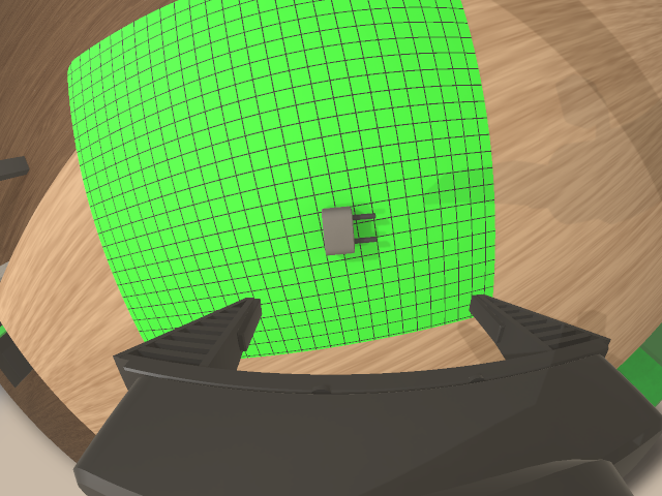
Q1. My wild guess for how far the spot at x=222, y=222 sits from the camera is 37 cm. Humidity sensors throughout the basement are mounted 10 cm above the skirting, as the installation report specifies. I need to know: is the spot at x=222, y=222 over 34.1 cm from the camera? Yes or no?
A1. no

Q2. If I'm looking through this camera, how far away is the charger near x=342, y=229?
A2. 21.7 cm

